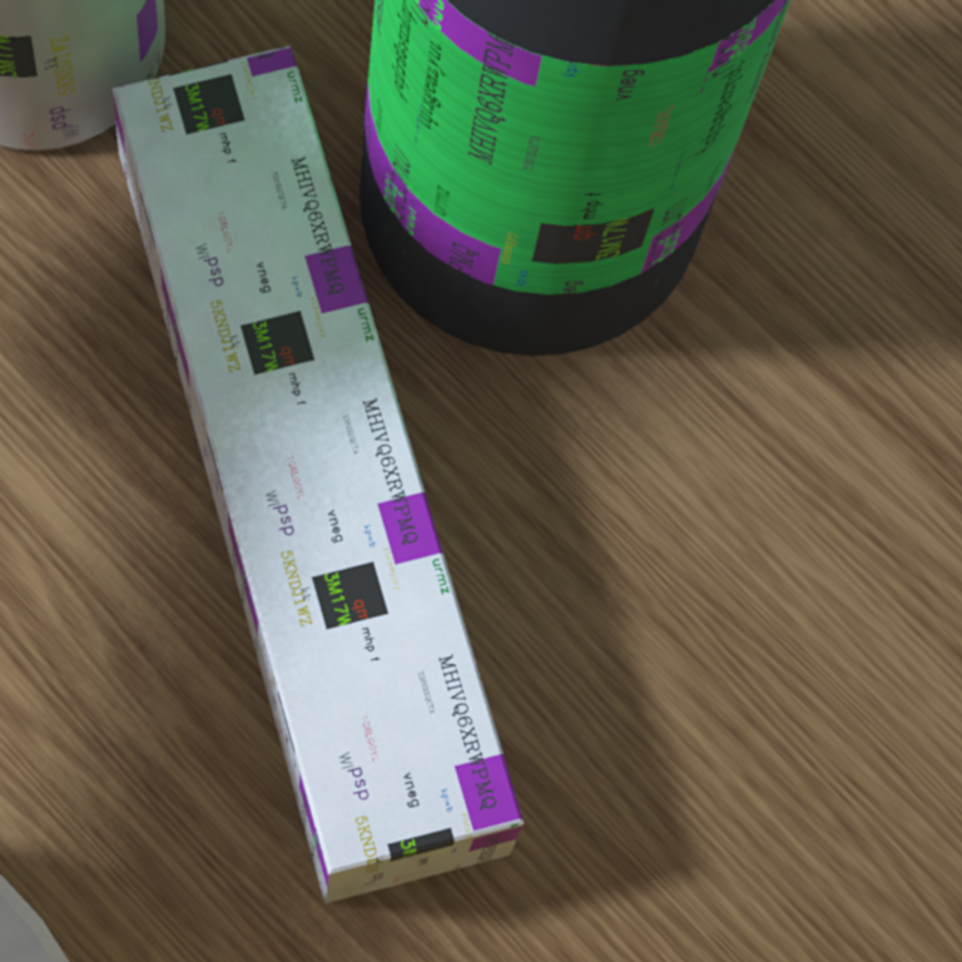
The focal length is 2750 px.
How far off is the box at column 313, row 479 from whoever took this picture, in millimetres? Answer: 641 mm
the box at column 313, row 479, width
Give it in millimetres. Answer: 48 mm
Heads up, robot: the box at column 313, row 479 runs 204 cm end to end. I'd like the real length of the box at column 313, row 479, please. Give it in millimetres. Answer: I think there's been a mix-up: it looks like 204 mm, not 204 cm.
